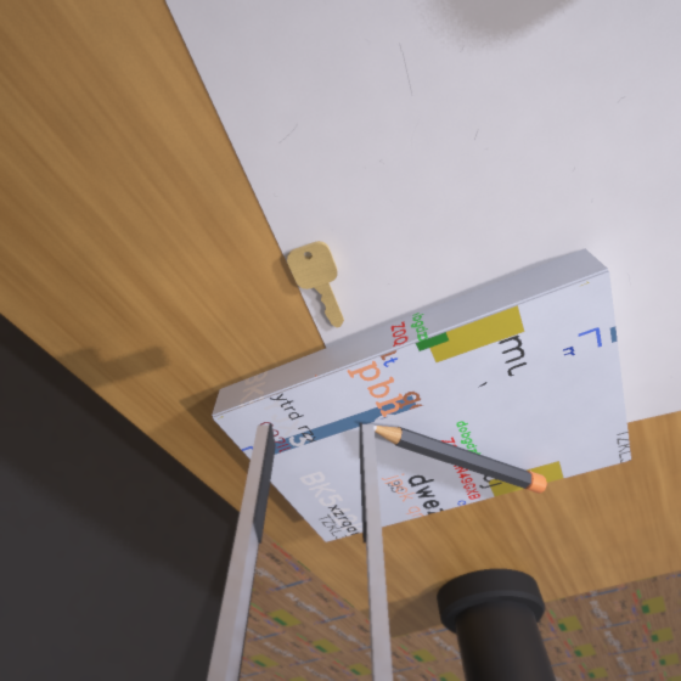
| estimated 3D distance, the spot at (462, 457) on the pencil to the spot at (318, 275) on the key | 12.6 cm |
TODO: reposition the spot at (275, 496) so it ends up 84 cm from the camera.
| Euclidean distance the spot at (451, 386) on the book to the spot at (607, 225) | 9.9 cm |
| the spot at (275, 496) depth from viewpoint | 30.5 cm |
